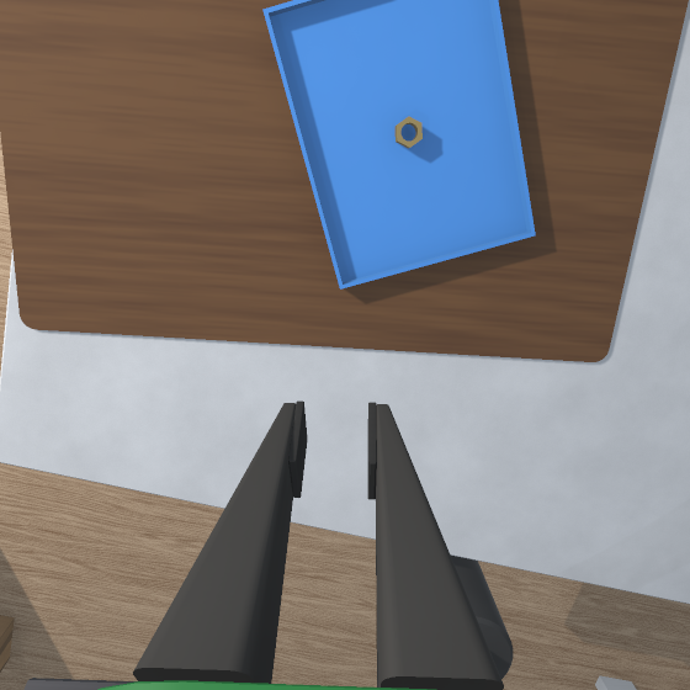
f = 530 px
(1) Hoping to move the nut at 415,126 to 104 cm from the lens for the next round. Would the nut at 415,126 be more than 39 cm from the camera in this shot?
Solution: no
